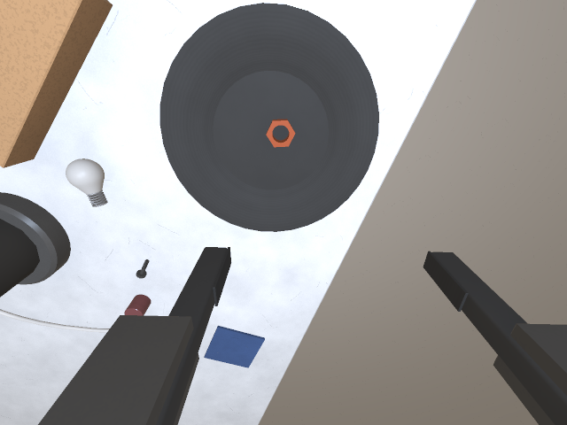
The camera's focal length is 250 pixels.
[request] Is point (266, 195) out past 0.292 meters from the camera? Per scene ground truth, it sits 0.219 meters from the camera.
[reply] no
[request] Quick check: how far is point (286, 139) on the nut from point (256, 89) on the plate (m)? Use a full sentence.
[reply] Taking depth into account, point (286, 139) on the nut and point (256, 89) on the plate are 0.041 meters apart.
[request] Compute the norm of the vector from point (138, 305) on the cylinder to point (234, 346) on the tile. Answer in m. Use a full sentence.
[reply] Point (138, 305) on the cylinder and point (234, 346) on the tile are 0.124 meters apart.
